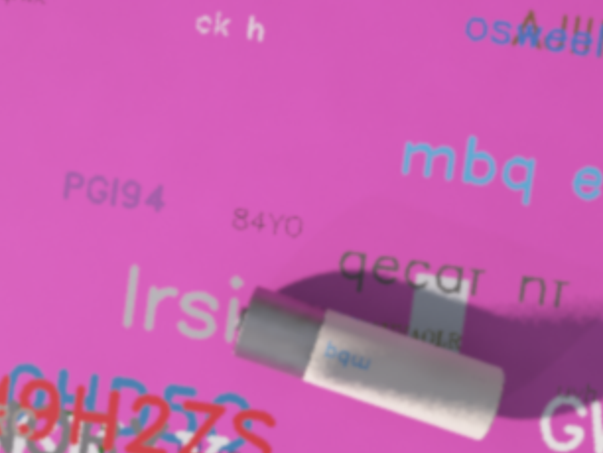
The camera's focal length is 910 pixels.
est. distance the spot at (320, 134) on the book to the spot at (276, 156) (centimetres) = 1
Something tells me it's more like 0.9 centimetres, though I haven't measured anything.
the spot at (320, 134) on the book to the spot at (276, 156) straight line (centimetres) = 1
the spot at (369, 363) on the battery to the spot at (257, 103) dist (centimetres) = 5.6
